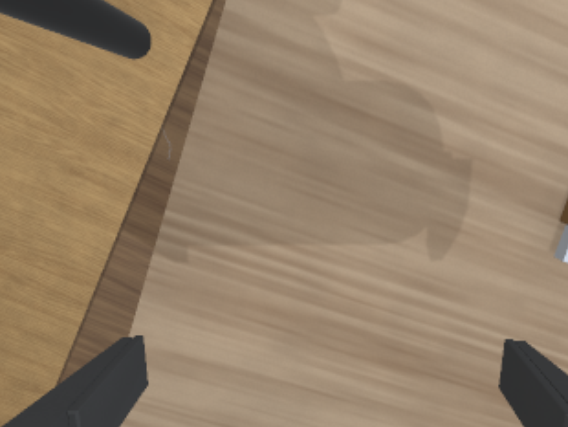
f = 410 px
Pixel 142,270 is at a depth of 183 mm.
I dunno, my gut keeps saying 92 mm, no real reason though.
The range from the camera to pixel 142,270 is 183 mm.
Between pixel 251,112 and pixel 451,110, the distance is 80 mm.
